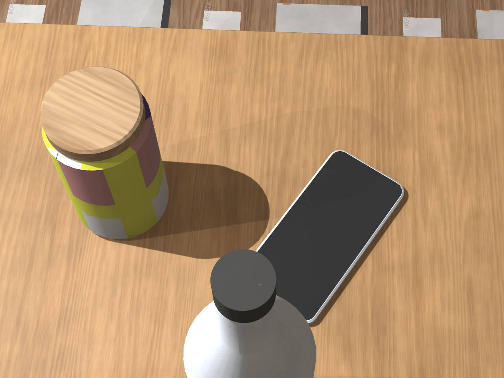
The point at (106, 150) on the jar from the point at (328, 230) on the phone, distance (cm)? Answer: 21.2 centimeters
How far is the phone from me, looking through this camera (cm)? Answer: 73.1 centimeters
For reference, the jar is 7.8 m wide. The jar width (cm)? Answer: About 7.8 centimeters, going by the photo. Is 7.8 m a typo?
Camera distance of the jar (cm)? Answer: 61.3 centimeters
